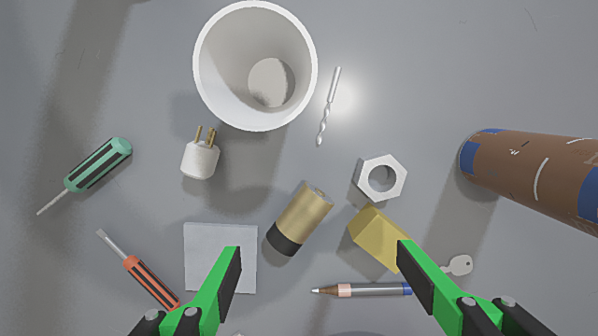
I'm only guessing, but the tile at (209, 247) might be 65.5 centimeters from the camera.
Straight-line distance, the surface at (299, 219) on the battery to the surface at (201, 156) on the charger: 9.7 centimeters.
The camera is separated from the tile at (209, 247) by 27.8 centimeters.
